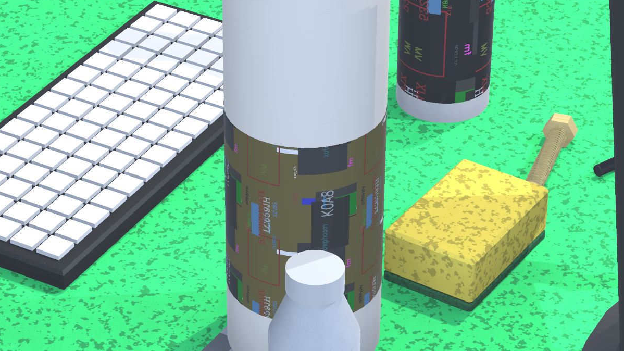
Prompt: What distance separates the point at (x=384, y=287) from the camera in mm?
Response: roughly 1369 millimeters

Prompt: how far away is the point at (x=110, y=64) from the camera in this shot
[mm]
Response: roughly 1546 millimeters

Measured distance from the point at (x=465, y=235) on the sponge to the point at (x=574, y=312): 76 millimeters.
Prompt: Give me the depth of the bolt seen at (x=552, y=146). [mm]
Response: roughly 1442 millimeters

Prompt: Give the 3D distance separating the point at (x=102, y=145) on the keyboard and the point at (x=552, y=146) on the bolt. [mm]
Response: roughly 280 millimeters

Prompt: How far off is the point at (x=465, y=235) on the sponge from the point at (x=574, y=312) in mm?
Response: 76 millimeters

